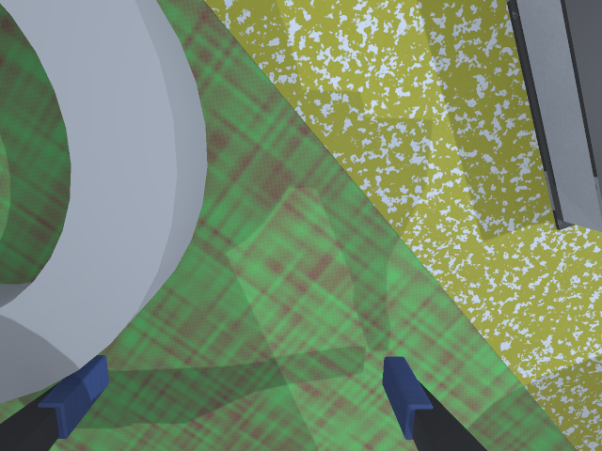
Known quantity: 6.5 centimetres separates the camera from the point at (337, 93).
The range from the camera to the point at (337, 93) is 6.5 centimetres.
